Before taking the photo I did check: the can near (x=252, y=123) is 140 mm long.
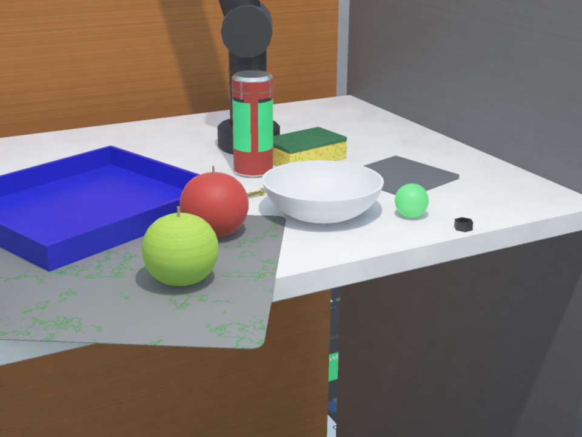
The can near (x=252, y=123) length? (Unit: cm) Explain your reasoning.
Actual size = 14.0 cm (as stated)
So the length is 14.0 cm.
